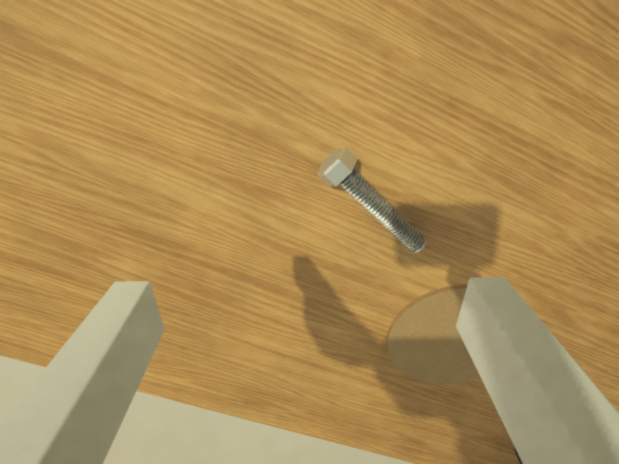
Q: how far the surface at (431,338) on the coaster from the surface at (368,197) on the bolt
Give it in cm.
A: Around 13.2 centimeters.
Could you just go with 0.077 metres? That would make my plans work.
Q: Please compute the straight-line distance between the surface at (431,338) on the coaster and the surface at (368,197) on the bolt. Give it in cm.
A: Around 13.2 centimeters.
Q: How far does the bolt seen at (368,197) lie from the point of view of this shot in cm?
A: Around 18.9 centimeters.
